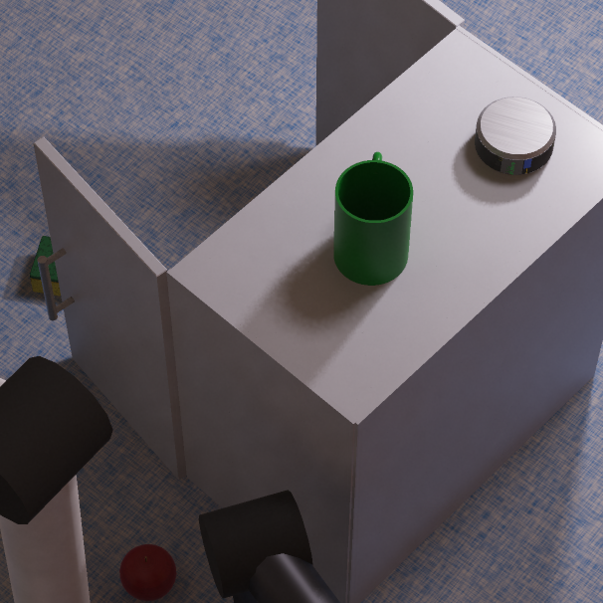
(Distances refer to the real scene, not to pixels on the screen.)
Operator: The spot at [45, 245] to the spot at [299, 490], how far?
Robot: 1.9 feet
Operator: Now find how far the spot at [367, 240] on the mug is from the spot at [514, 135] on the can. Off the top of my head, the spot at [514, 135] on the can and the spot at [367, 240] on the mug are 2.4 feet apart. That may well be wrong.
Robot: 0.8 feet
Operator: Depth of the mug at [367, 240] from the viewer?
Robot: 6.7 feet
